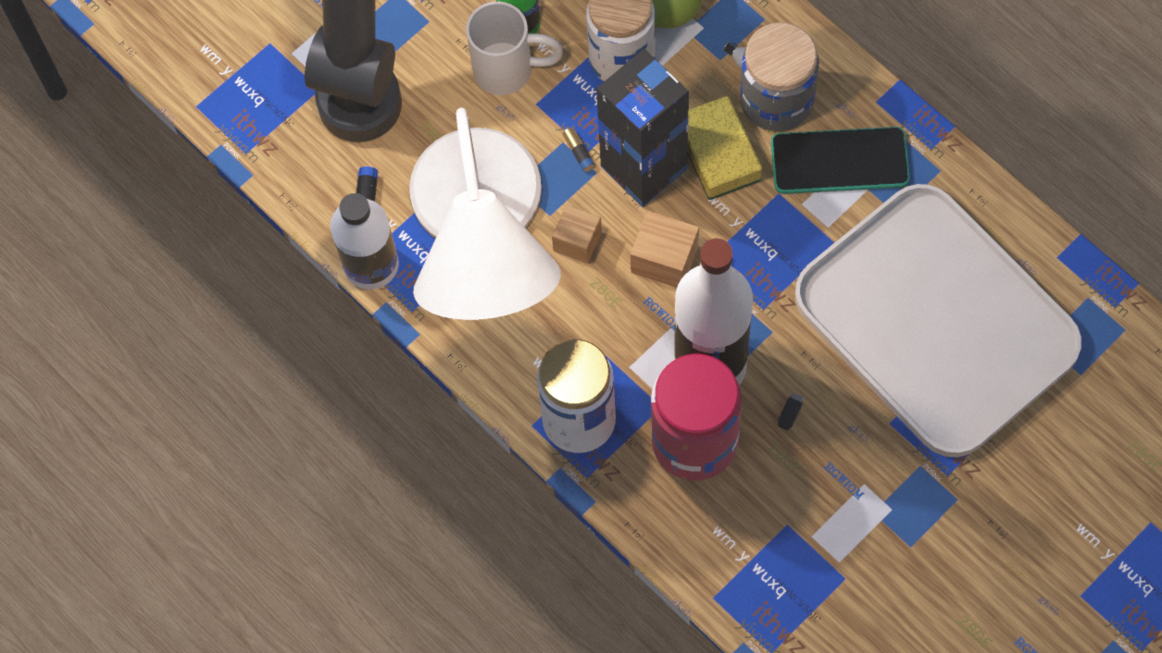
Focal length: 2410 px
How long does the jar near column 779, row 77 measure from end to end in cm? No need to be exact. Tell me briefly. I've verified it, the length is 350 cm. 350 cm can't be right. It looks like about 12 cm.
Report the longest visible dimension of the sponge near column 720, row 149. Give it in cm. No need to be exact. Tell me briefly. 10 cm, roughly.
